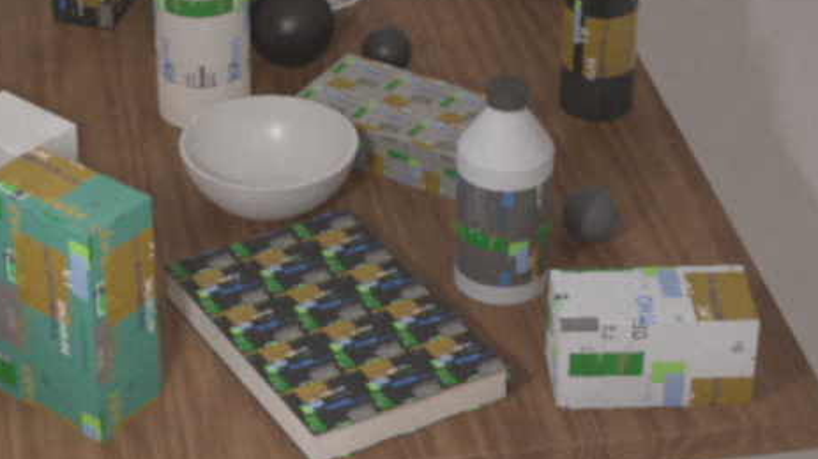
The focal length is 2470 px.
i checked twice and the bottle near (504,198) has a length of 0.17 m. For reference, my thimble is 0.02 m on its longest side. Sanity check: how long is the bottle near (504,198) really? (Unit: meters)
0.17 m

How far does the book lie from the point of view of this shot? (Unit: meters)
approx. 1.7 m

